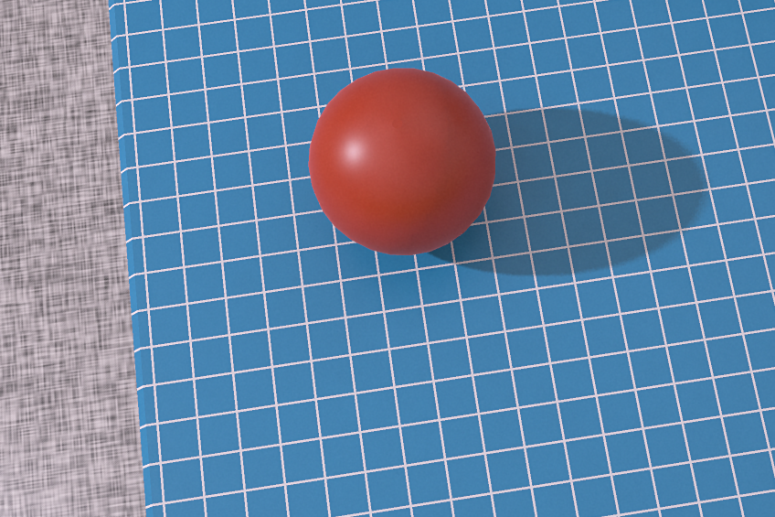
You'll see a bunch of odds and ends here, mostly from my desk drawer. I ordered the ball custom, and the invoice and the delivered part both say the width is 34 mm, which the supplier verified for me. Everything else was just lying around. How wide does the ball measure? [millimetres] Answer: 34
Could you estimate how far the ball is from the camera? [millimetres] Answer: 225
